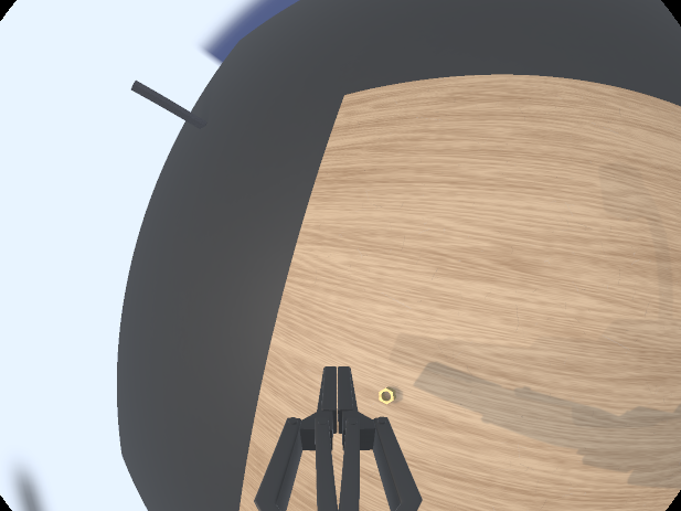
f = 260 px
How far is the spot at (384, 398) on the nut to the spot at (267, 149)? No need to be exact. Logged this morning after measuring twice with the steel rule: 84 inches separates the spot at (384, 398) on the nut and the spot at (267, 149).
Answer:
84 inches
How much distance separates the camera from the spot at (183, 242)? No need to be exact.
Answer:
98 inches
